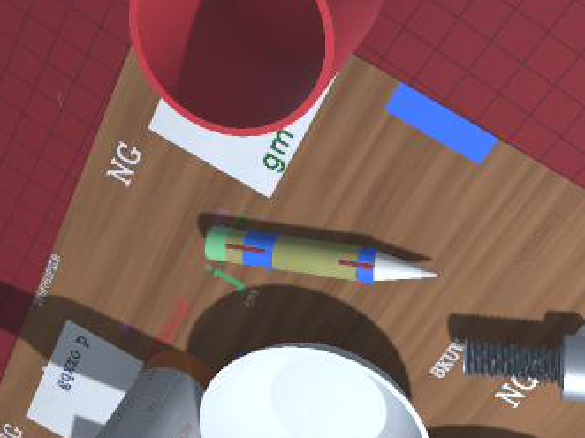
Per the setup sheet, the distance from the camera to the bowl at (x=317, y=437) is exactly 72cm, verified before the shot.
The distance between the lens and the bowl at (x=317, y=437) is 72cm.
